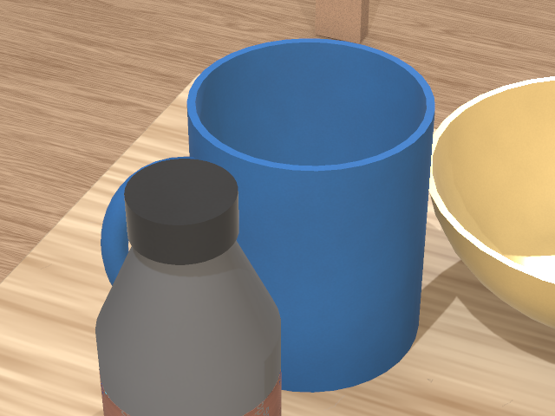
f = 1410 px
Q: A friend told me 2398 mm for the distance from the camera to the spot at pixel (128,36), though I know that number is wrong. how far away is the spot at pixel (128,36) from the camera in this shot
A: roughly 2489 mm
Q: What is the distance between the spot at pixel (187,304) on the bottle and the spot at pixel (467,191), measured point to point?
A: roughly 242 mm
